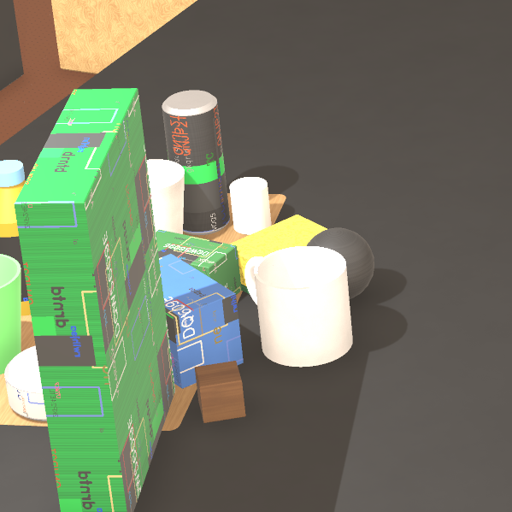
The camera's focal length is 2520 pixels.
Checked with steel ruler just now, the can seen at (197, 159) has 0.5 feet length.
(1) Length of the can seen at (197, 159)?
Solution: 0.5 feet
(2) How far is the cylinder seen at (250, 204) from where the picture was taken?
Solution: roughly 8.6 feet
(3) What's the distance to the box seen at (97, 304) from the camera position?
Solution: roughly 6.8 feet
